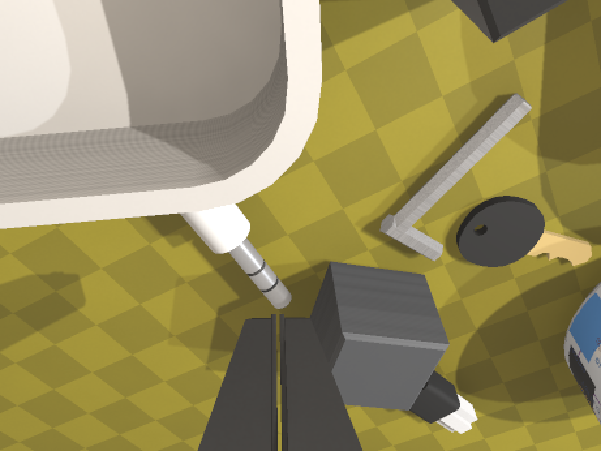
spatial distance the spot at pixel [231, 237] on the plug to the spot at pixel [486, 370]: 12 cm
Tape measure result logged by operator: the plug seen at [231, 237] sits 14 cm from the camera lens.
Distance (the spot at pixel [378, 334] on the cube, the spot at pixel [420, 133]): 5 cm
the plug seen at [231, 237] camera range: 14 cm
